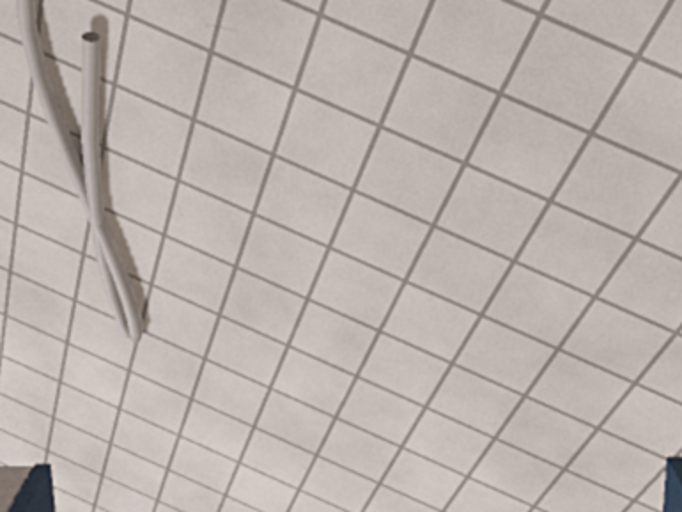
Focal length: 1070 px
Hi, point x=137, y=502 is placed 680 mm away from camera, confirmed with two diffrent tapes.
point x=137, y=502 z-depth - 680 mm
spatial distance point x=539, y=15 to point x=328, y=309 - 190 mm
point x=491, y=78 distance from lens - 402 mm
